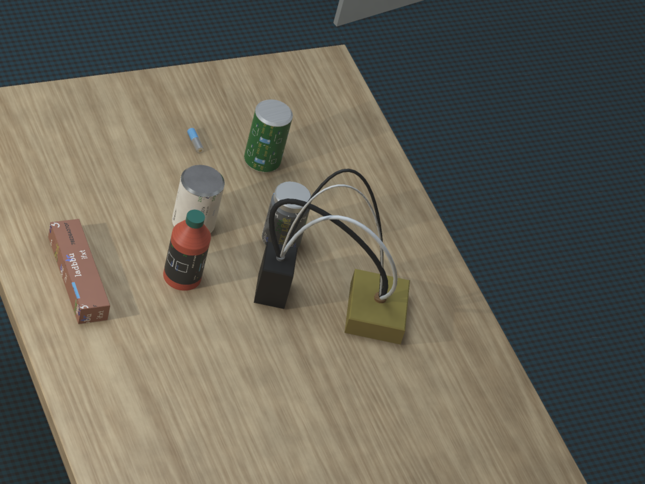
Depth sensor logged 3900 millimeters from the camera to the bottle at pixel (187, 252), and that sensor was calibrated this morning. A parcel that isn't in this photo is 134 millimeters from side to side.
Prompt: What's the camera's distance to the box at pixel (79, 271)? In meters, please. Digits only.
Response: 3.9

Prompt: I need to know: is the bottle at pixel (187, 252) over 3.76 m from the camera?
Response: yes

